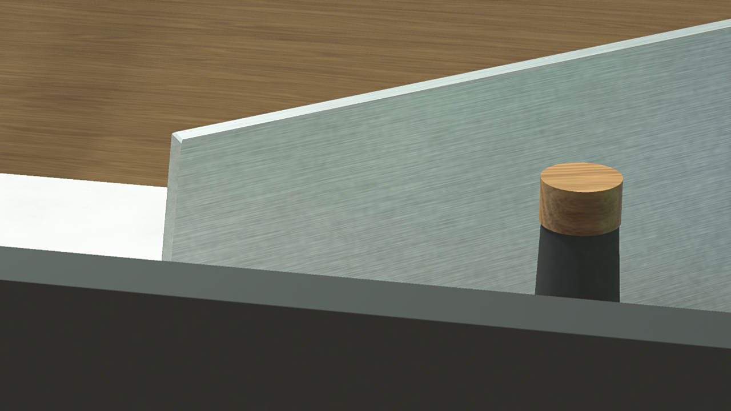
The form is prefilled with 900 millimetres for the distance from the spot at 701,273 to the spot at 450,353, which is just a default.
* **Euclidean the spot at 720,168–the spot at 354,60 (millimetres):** 2815
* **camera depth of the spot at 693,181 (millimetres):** 1191
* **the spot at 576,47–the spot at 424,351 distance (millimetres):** 3487
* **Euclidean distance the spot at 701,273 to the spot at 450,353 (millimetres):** 645
